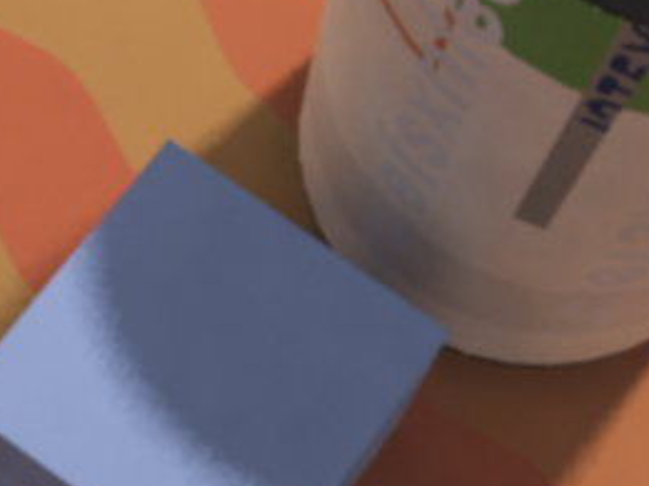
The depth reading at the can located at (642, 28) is 16.2cm.
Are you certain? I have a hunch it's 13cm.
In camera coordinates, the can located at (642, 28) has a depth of 16.2cm.
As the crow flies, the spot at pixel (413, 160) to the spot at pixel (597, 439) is 6.9cm.
